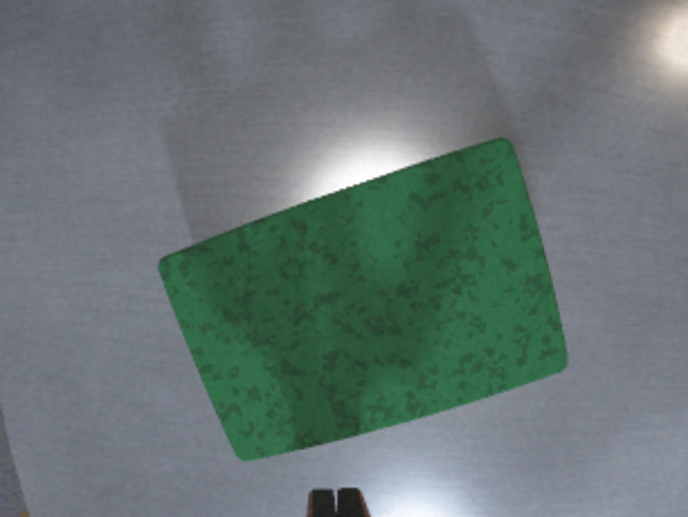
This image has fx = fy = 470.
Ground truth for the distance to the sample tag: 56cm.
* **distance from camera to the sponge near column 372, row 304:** 12.8cm.
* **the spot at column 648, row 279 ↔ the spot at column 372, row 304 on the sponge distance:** 11.2cm.
